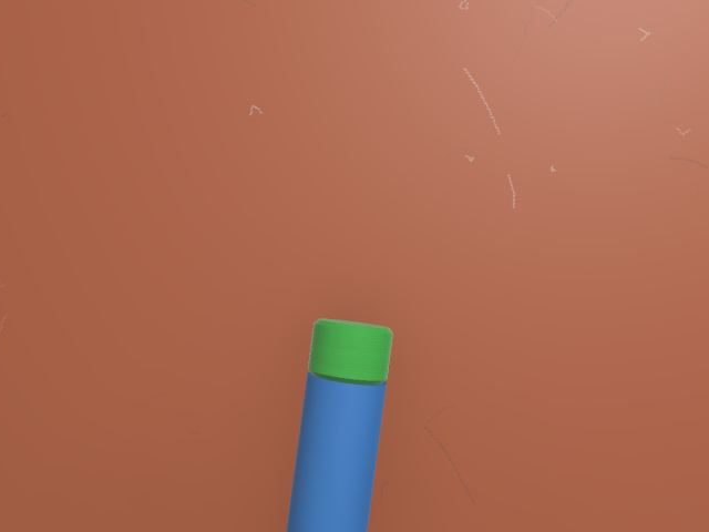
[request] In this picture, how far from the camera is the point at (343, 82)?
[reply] 17.3 centimeters
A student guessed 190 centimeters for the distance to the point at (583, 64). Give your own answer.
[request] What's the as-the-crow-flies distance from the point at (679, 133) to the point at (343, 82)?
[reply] 7.8 centimeters
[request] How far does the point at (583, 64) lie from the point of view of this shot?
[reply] 17.3 centimeters
